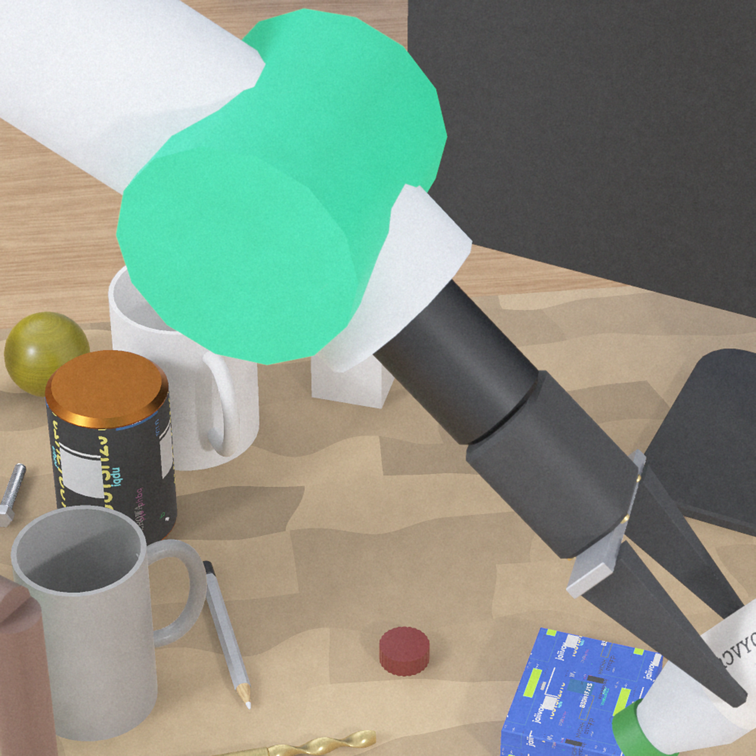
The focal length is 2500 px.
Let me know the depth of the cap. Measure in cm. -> 146
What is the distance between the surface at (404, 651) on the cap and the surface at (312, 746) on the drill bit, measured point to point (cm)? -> 9
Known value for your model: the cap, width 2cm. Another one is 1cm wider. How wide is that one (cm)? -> 3
